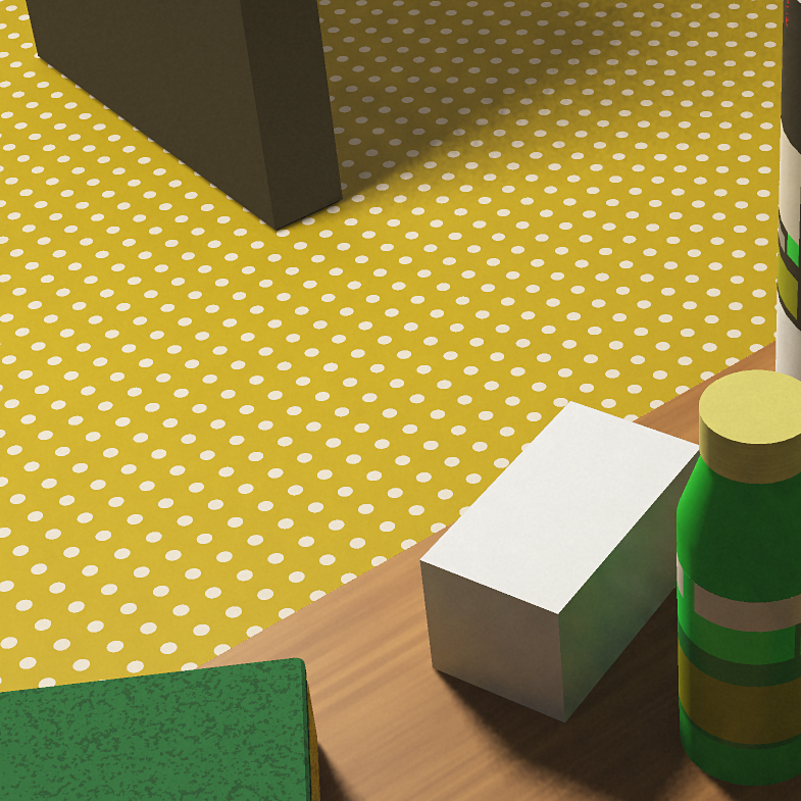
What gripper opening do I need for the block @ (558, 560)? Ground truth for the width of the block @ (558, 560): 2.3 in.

2.3 in

